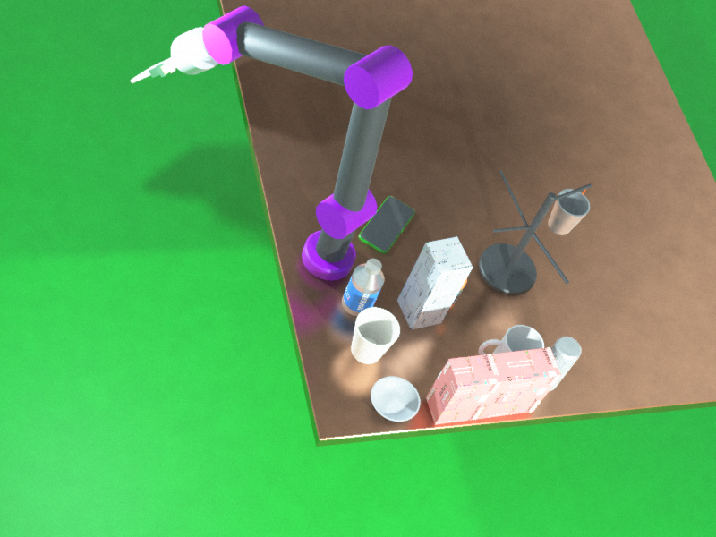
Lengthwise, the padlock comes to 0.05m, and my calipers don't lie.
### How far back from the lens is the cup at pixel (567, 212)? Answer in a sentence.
The camera depth at the cup at pixel (567, 212) is 2.38m.

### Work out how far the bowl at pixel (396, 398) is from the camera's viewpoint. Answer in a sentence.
The camera depth at the bowl at pixel (396, 398) is 2.31m.

